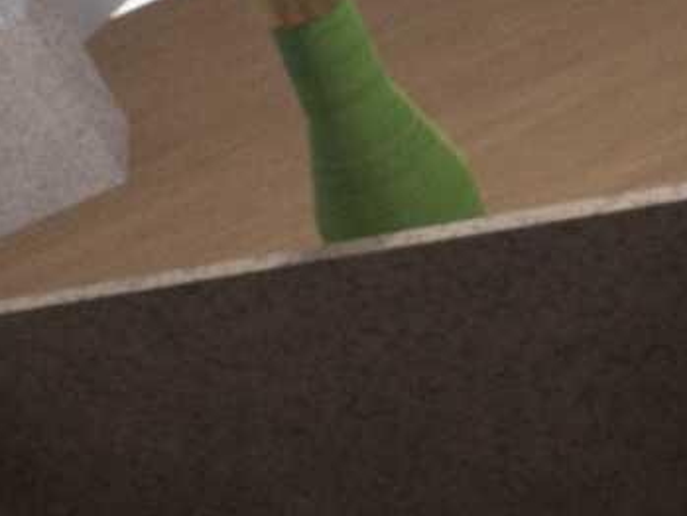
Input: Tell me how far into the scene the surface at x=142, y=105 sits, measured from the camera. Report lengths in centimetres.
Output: Approx. 373.9 centimetres.
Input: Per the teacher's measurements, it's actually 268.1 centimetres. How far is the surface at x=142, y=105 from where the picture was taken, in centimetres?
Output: 268.1 centimetres.
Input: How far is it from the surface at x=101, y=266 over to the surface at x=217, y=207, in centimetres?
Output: Approx. 23.3 centimetres.
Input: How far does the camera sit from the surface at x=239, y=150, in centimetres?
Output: Approx. 227.1 centimetres.
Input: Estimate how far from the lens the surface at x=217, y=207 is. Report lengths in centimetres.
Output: Approx. 210.8 centimetres.
